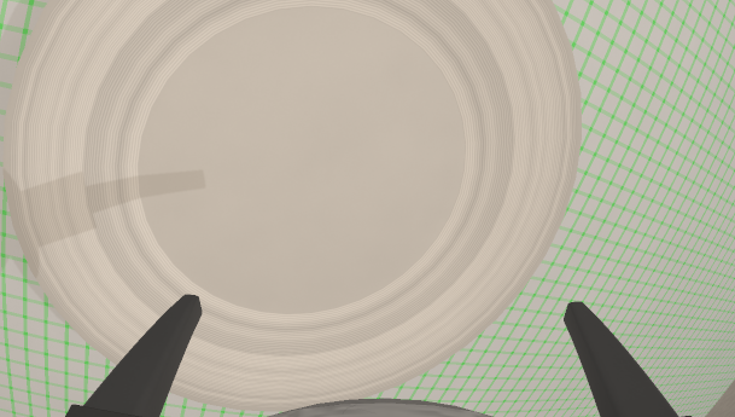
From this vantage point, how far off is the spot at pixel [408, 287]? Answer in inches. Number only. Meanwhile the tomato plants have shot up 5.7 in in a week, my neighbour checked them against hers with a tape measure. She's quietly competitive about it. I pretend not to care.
10.2
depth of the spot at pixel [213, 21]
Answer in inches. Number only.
6.9
